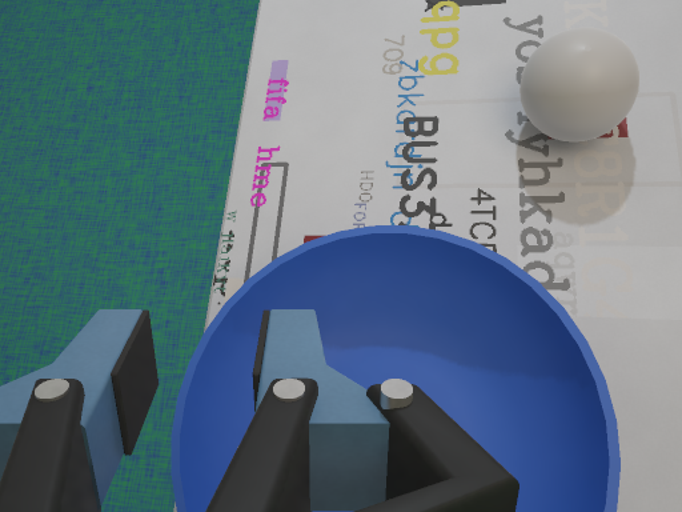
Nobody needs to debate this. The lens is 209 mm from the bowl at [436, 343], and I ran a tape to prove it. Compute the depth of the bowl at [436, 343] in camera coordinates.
209 mm

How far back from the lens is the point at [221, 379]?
200 mm

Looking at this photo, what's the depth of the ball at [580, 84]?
201 mm

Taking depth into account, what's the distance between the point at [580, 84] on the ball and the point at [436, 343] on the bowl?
95 mm

